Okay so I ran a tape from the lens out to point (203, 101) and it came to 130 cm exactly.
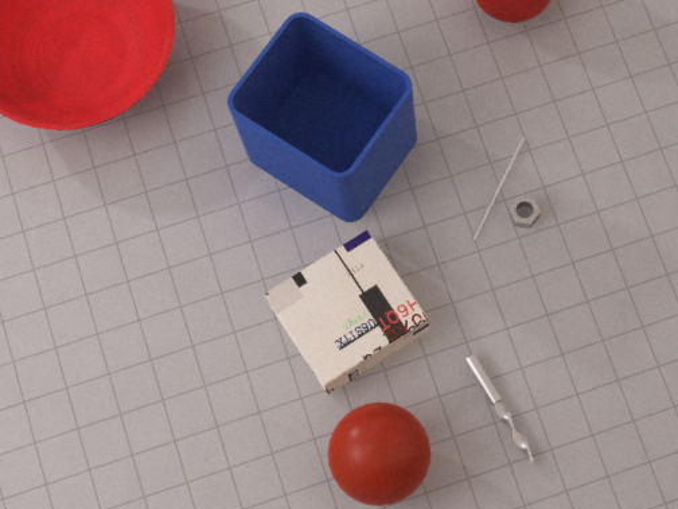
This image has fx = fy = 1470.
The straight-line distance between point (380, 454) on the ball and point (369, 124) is 31 cm.
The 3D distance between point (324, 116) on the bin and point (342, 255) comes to 14.1 cm.
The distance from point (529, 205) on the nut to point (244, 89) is 25.6 cm.
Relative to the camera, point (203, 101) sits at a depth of 130 cm.
